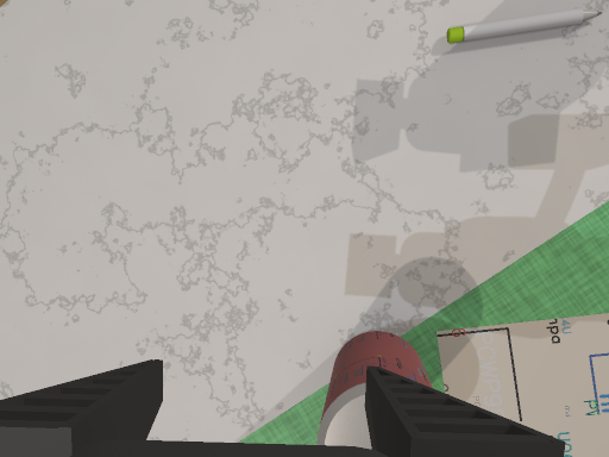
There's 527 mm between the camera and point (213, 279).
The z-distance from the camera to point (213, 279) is 527 mm.
